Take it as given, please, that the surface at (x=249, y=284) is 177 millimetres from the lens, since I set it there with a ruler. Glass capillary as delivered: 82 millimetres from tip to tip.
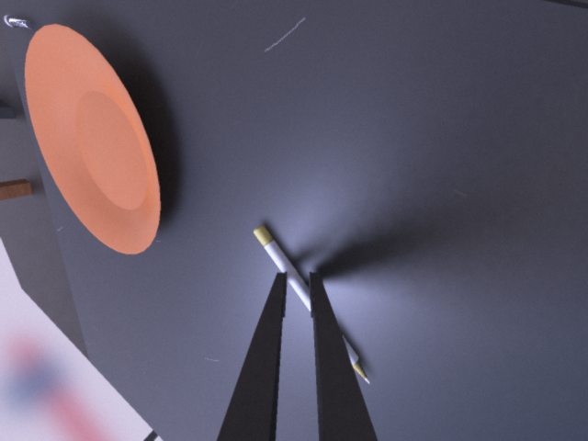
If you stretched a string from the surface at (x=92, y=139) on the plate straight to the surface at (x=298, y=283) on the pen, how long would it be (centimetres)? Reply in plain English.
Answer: The distance from the surface at (x=92, y=139) on the plate to the surface at (x=298, y=283) on the pen is 20.9 centimeters.
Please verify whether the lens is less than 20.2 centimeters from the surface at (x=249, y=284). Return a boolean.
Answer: true
